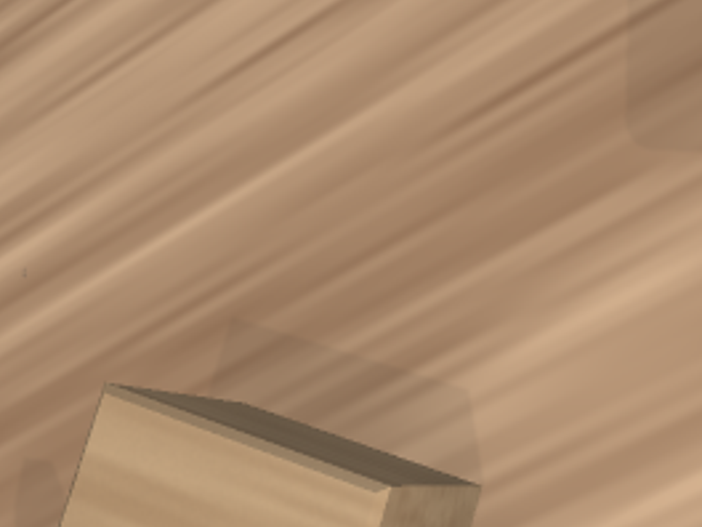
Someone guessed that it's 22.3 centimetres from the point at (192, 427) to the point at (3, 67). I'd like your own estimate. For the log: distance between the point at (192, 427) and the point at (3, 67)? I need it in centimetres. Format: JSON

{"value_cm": 10.2}

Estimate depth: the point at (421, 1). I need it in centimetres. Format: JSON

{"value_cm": 16.4}

